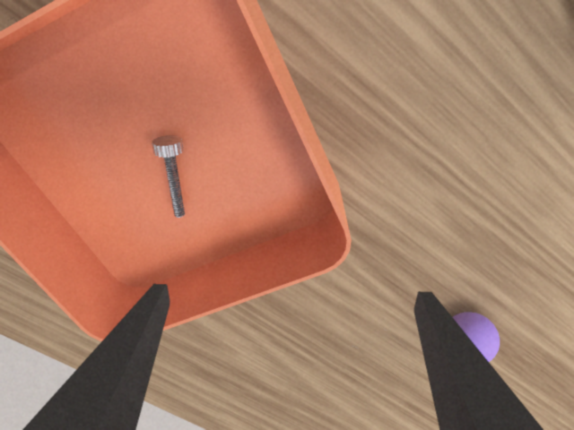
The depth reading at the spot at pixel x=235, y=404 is 0.45 metres.
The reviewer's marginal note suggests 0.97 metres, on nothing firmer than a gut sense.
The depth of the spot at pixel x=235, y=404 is 0.45 metres.
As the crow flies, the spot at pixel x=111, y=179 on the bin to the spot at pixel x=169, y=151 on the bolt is 0.06 metres.
